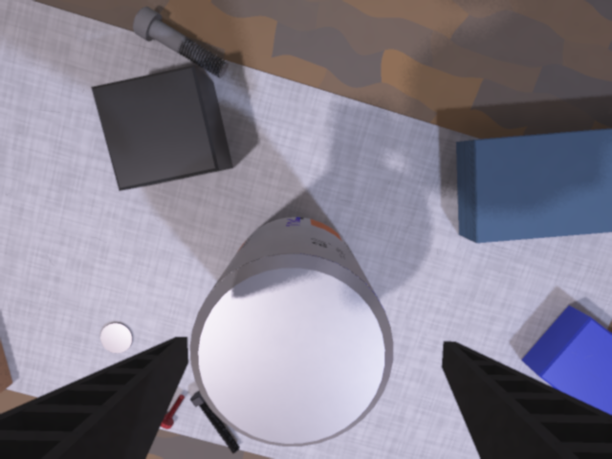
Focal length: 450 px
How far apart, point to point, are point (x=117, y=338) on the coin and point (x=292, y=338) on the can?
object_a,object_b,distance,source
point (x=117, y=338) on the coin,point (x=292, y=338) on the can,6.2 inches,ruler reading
The vector from point (x=117, y=338) on the coin to point (x=292, y=338) on the can has a length of 6.2 inches.
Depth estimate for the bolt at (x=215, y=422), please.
Relative to the camera, the bolt at (x=215, y=422) sits at a depth of 10.7 inches.
